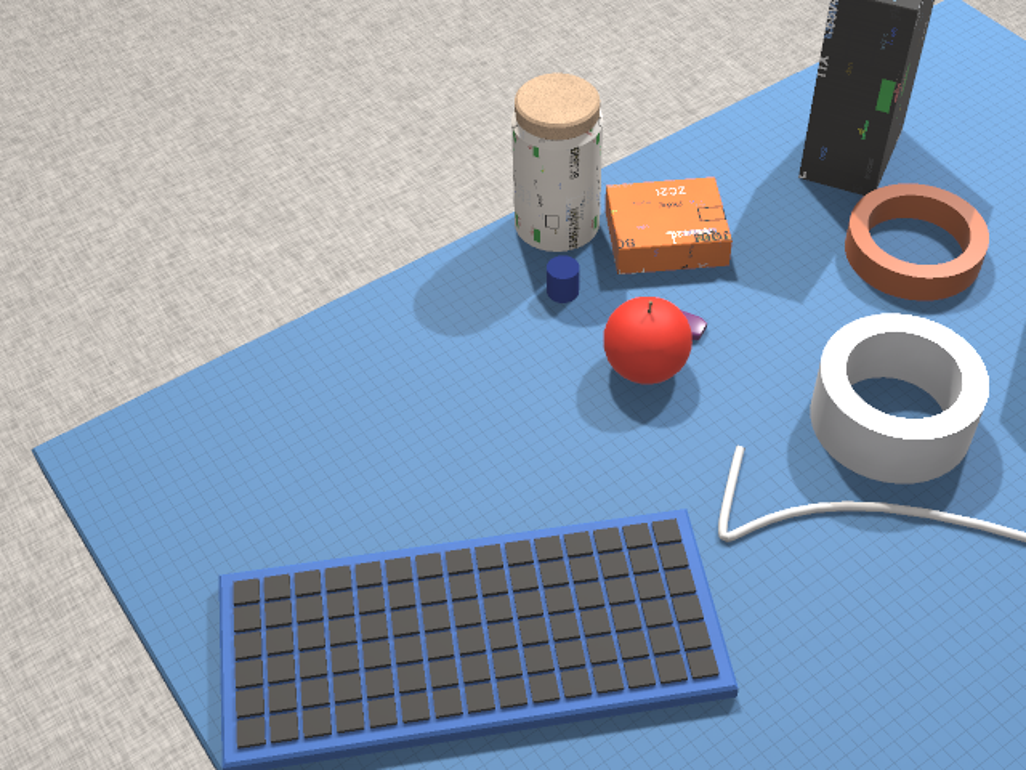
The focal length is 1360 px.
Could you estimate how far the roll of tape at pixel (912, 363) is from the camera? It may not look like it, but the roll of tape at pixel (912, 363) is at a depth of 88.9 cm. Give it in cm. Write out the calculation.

Distance from the camera ≈ 88.9 cm (from the question)
Answer: 88.9 cm
